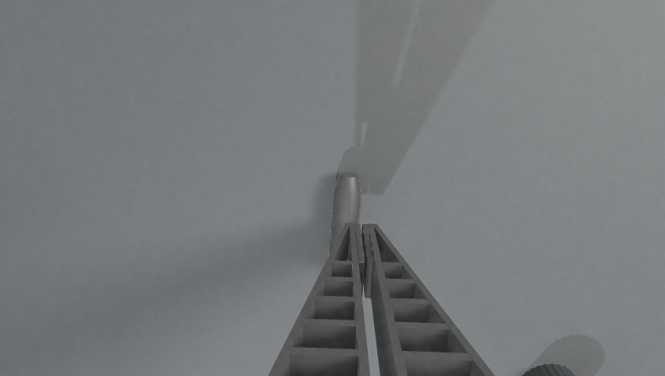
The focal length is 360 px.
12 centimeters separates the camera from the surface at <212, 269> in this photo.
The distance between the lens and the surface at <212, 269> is 12 centimeters.
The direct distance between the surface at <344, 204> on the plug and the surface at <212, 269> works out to 5 centimeters.
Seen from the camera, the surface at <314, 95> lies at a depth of 10 centimeters.
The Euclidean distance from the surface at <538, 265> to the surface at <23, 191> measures 16 centimeters.
